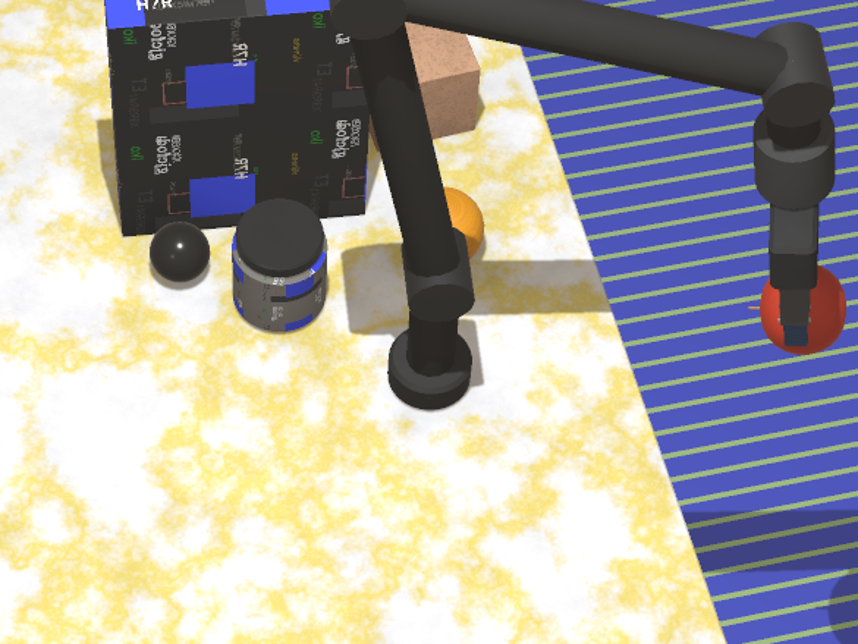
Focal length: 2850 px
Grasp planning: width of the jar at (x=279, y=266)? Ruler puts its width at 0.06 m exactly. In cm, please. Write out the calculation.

Actual size = 6.0 cm (as stated)
No estimate is needed, so the answer is 6.0 cm.
